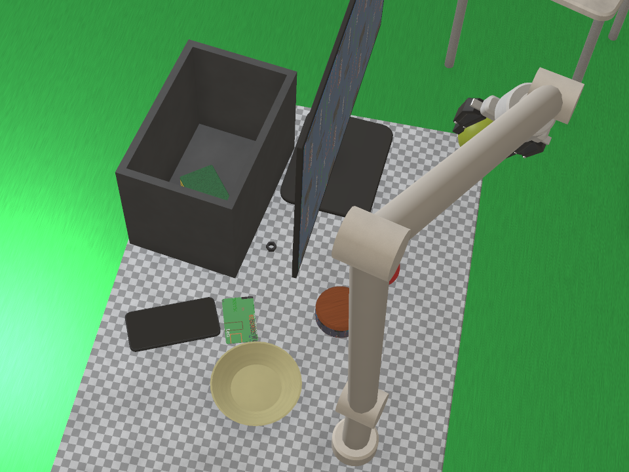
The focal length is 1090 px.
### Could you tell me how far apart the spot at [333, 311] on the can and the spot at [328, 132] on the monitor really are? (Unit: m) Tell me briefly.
The distance is about 0.3 metres.

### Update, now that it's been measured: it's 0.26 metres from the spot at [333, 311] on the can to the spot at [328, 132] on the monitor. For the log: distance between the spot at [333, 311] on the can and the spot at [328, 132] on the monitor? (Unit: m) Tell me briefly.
Straight line: 0.26 metres.

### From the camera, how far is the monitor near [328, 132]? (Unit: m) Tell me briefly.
The depth is 1.49 metres.

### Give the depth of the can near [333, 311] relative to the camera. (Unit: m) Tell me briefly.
That's 1.57 metres.

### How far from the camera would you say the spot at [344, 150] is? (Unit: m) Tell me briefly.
The depth is 1.74 metres.

